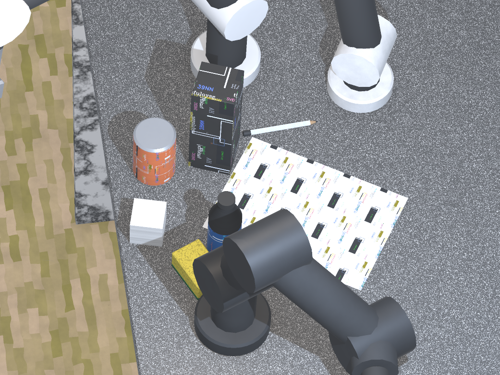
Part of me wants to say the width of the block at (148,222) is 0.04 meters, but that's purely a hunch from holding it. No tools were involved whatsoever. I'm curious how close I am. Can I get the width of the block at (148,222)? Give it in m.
0.06 meters
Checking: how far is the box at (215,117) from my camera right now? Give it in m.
4.93 meters
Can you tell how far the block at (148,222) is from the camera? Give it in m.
4.93 meters
